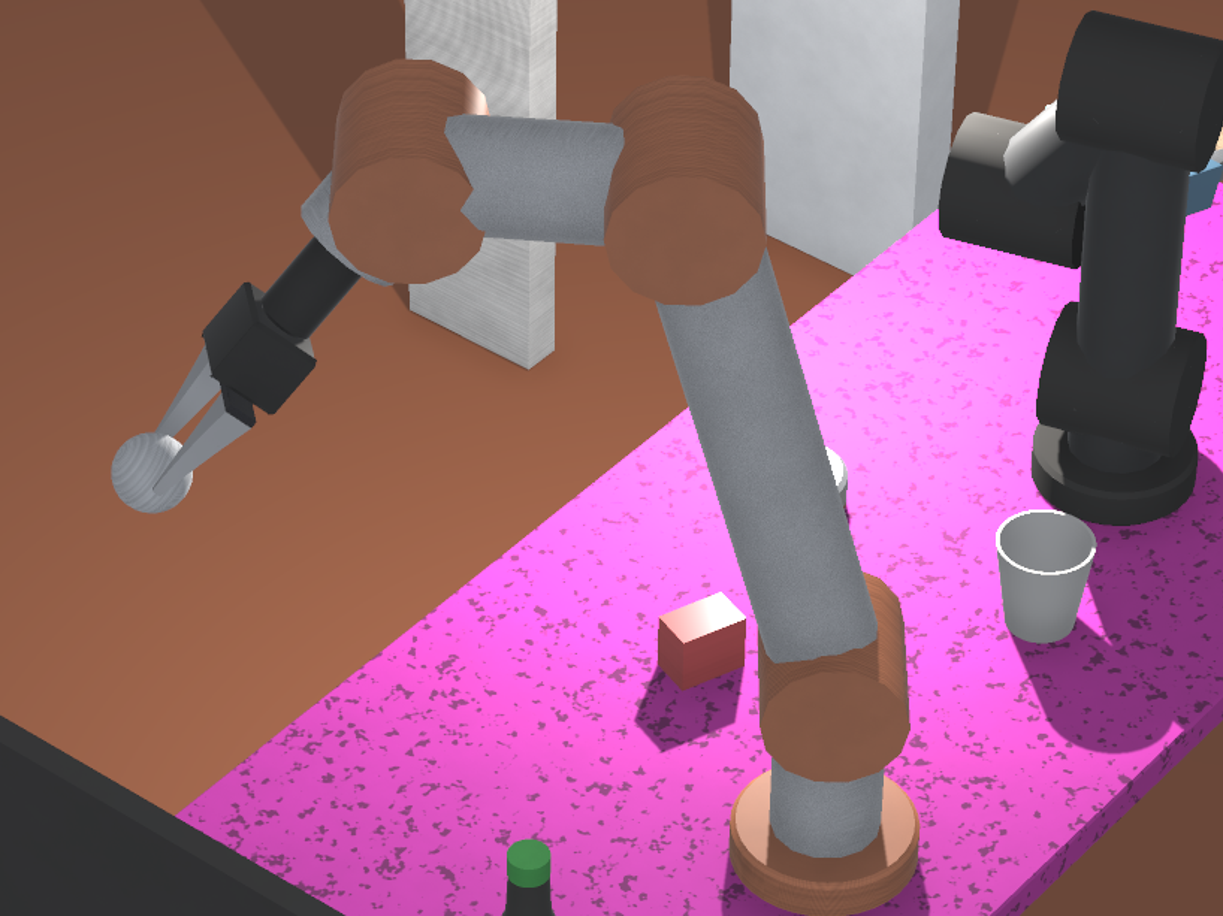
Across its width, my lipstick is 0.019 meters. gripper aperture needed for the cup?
0.07 meters.
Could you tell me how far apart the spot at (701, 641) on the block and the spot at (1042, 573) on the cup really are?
0.27 meters.
